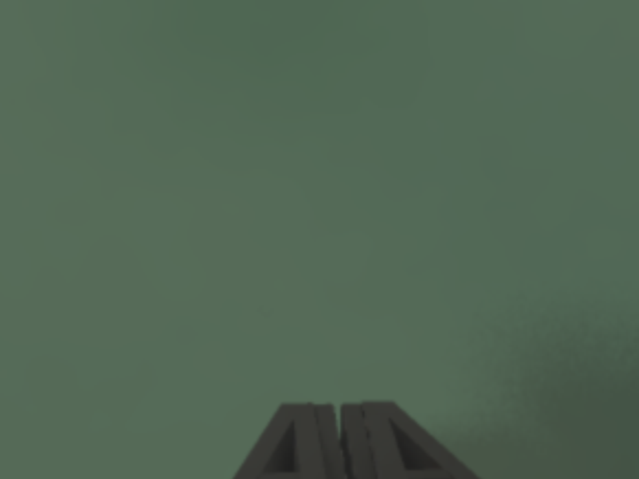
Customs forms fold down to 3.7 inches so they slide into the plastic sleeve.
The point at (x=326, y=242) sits 10.5 inches from the camera.
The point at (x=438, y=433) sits 10.9 inches from the camera.
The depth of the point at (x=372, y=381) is 10.8 inches.
